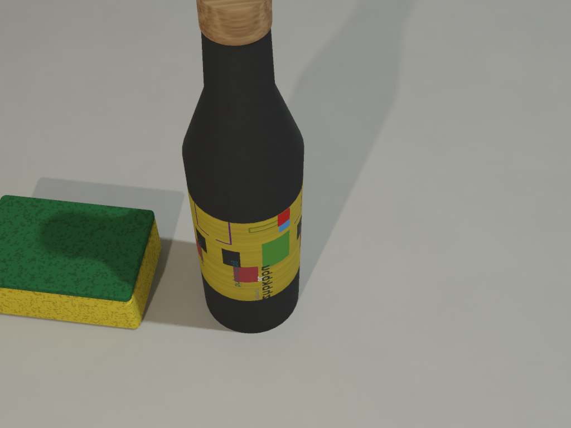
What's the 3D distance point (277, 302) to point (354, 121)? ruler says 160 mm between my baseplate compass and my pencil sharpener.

about 188 mm

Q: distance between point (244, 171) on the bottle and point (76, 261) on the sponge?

about 154 mm

